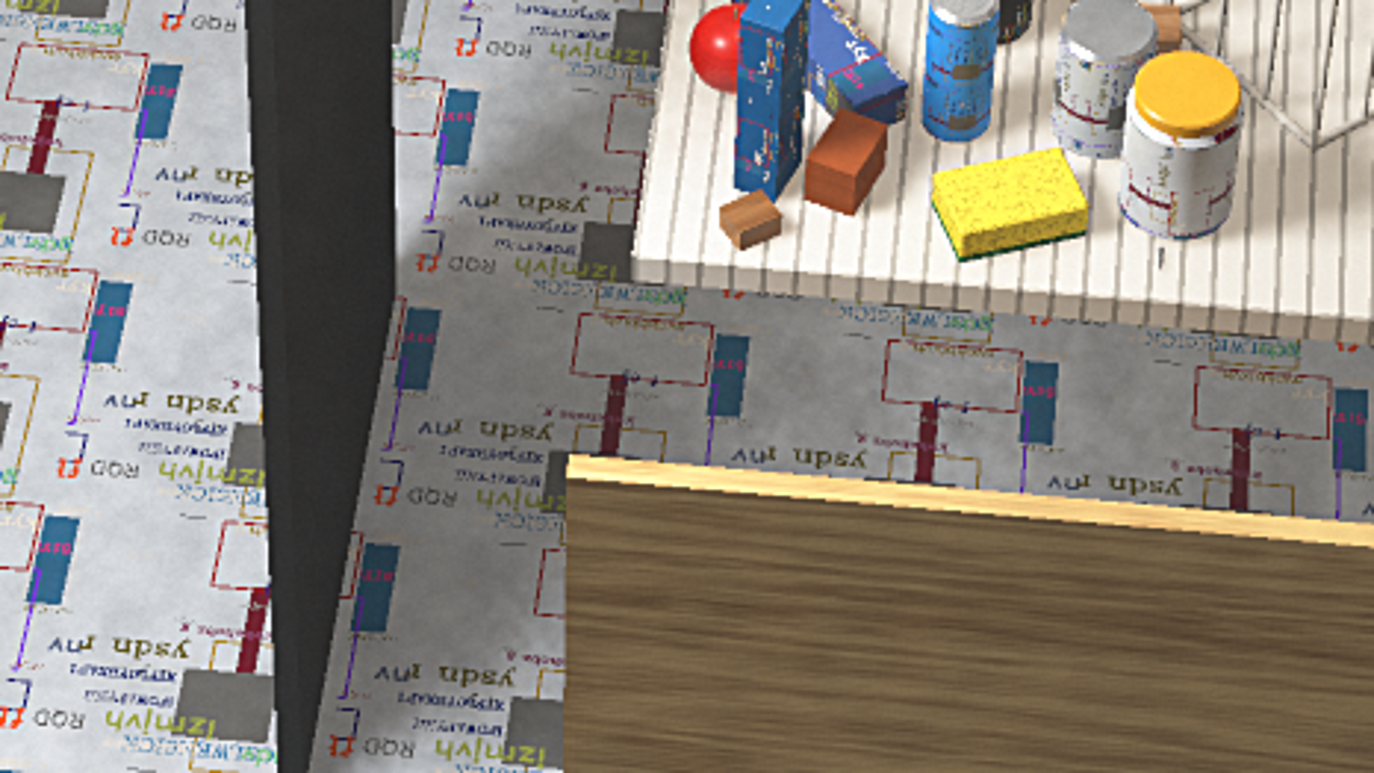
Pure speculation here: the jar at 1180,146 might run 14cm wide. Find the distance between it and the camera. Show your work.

Physical size ~ 8.3 cm
Edge pixels: (1126, 139), (1237, 153)
Apparent size = sqrt((1237 - 1126)**2 + (153 - 139)**2) = 112 px
Focal length ~ 5840 px
Distance from the camera = focal length * physical size / apparent size = 5840 * 8.3 / 112 = 432.8 cm
